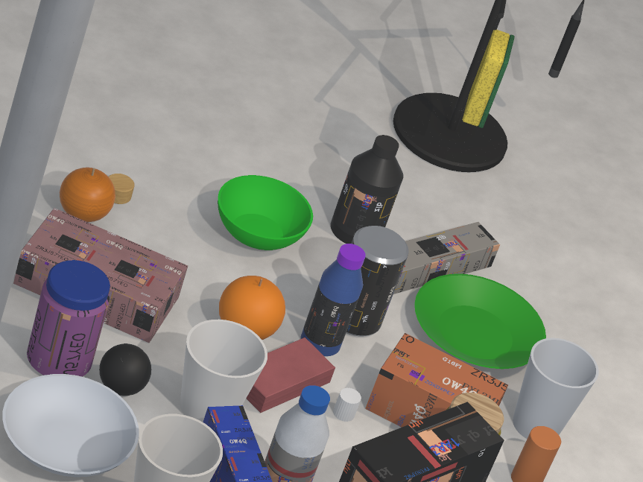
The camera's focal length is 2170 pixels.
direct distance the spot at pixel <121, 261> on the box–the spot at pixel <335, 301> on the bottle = 0.25 m
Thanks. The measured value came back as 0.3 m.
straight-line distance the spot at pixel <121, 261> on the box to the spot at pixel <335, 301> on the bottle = 0.3 m
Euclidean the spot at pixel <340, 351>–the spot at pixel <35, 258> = 0.45 m
